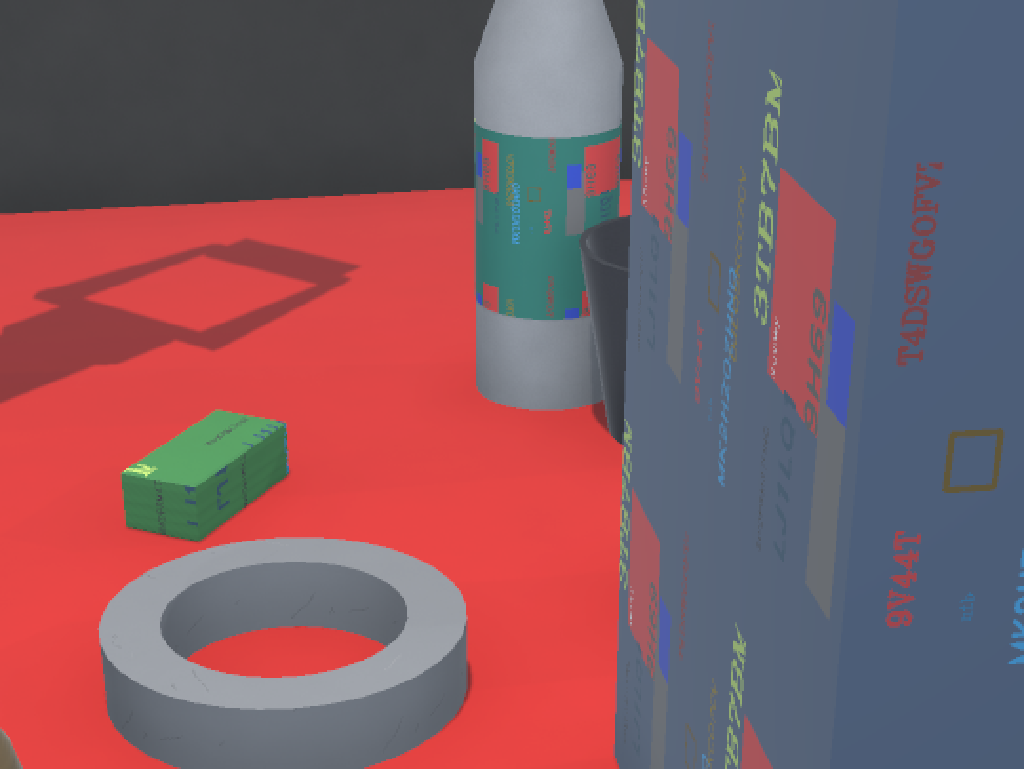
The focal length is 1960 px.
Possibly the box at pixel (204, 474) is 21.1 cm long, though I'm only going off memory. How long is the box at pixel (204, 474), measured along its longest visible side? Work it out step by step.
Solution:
Depth: about 72.6 cm
Edges: (131, 526), (286, 422)
Apparent size = sqrt((286 - 131)^2 + (526 - 422)^2) = 187 px
Physical size = depth * apparent size / focal length = 72.6 * 187 / 1960 = 6.9 cm
